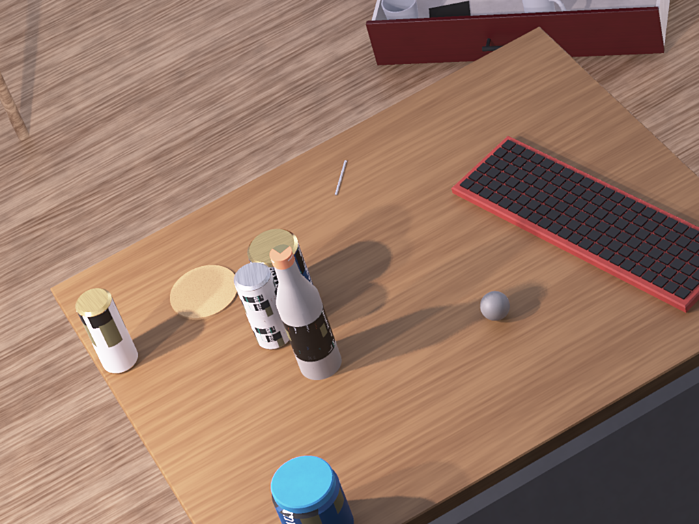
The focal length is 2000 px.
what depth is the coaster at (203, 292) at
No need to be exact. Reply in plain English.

Approximately 295 cm.

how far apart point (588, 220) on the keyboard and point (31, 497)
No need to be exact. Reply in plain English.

Straight line: 149 cm.

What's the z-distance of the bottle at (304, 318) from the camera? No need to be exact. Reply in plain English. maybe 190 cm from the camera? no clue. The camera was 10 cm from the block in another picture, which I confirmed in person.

About 270 cm from the camera.

